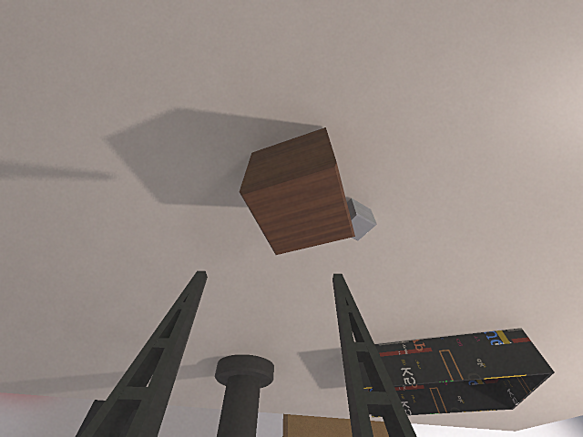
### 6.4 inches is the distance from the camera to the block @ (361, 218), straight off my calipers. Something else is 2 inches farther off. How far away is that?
8.4 inches

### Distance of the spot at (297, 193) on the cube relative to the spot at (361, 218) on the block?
~2.6 inches

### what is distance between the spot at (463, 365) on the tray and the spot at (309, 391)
~11.6 inches

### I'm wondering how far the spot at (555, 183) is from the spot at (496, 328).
~8.7 inches

